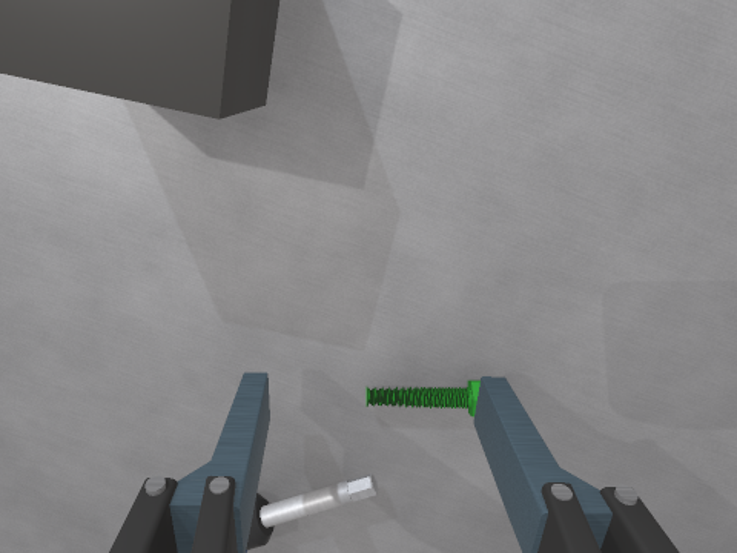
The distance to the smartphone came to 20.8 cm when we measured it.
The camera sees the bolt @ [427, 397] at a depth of 18 cm.
